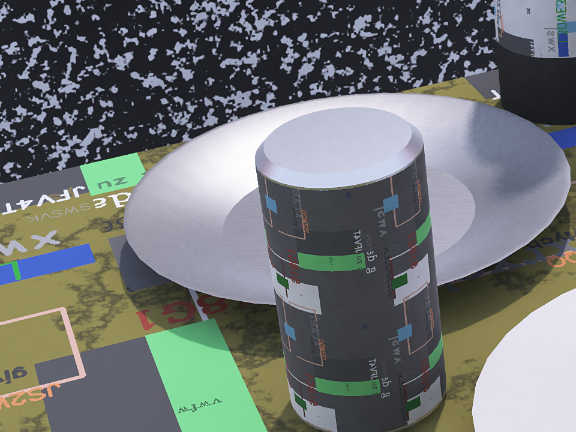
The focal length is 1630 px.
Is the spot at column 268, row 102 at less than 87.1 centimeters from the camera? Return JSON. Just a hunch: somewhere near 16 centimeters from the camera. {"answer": false}
